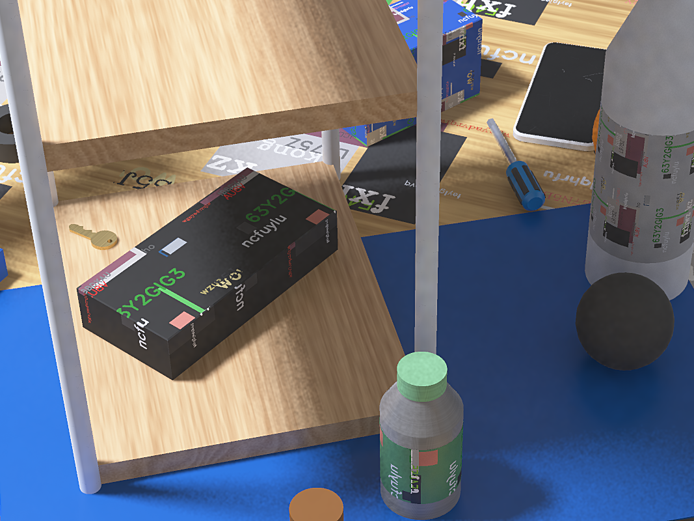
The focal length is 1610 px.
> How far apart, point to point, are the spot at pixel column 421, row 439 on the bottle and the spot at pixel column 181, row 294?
roughly 223 mm
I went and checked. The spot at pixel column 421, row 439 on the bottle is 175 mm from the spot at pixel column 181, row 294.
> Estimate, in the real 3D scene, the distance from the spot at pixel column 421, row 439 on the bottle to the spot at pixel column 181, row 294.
It comes to 175 mm.
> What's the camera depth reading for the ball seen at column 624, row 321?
It's 839 mm away.
